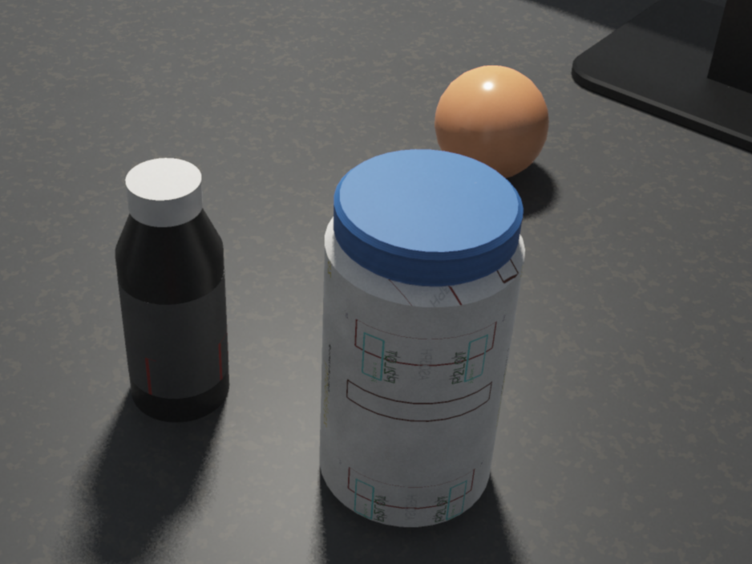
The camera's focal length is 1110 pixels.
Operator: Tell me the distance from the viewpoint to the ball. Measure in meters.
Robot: 0.615m.
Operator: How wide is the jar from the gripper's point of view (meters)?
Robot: 0.07m.
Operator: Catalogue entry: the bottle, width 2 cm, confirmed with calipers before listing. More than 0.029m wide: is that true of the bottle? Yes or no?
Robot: No.
